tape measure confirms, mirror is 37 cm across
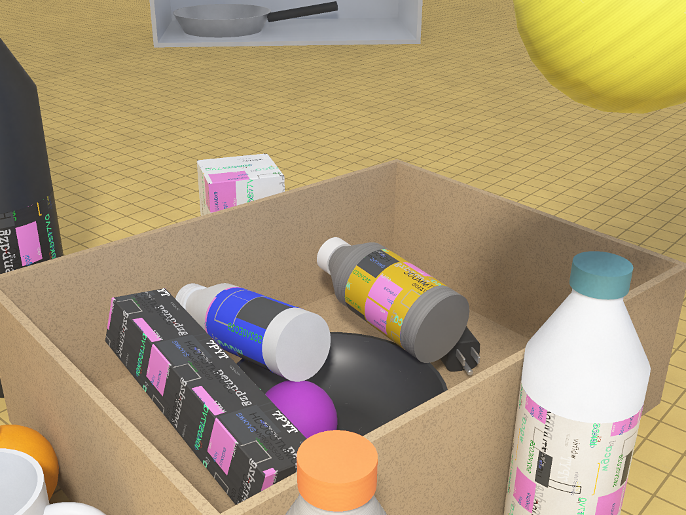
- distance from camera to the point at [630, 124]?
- 131.5 cm
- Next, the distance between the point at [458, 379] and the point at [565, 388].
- 23.4 cm
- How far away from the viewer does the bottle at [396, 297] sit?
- 59.1 cm
